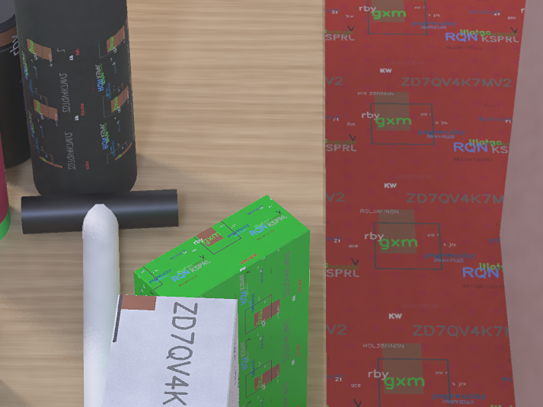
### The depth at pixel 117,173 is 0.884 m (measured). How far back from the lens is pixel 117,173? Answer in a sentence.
It's 0.884 m away.

